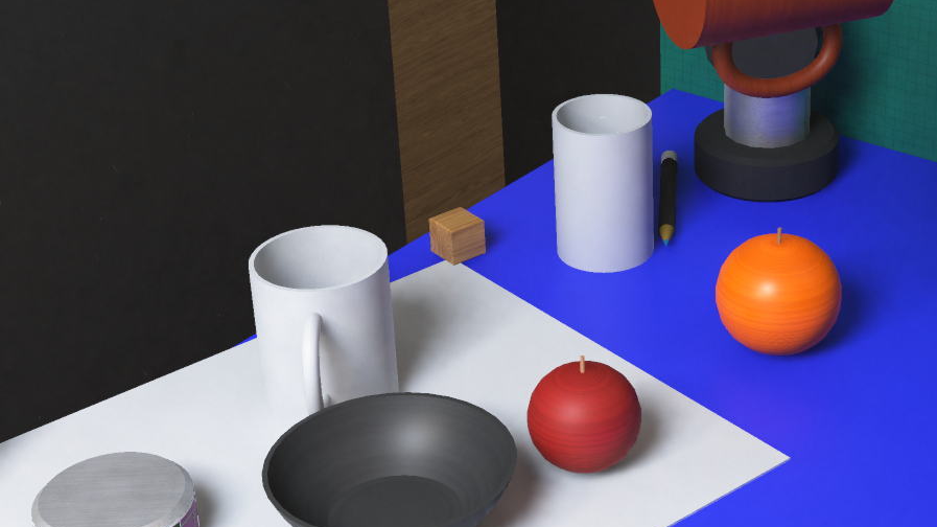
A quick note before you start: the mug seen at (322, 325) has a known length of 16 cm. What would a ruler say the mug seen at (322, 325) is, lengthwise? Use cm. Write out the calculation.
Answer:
Physical size = 16.0 cm (as stated)
So the length is 16.0 cm.
